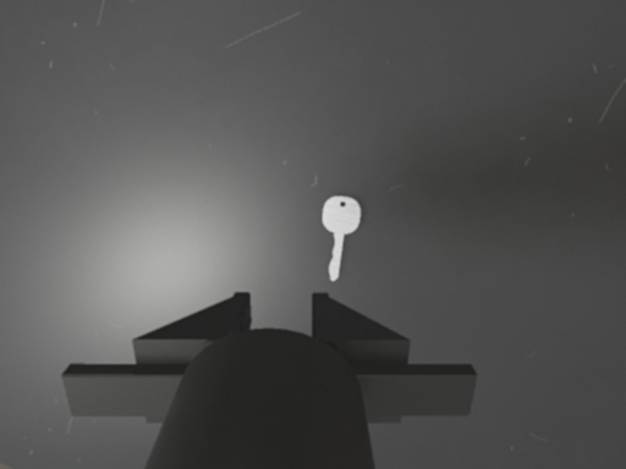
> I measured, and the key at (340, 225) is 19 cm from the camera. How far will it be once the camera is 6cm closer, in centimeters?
13cm.
